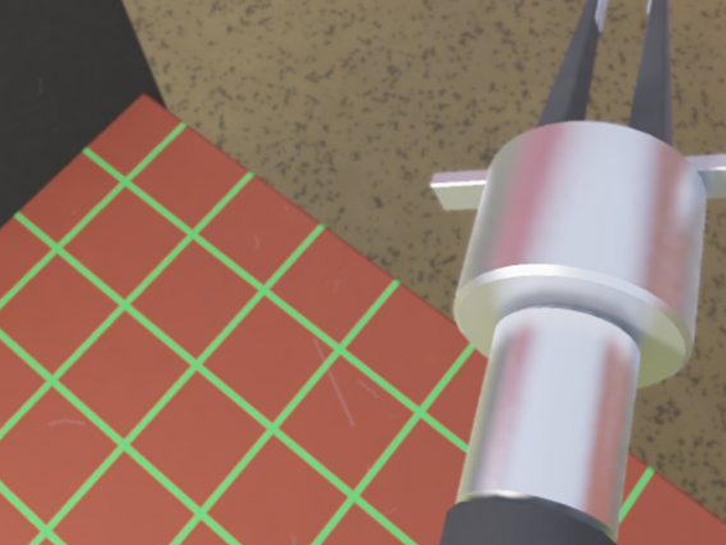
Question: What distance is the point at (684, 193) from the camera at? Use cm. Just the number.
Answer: 25.5

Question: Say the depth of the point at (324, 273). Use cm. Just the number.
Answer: 51.7

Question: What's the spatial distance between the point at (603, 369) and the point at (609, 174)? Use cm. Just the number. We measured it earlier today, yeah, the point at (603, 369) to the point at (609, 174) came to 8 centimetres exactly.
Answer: 8

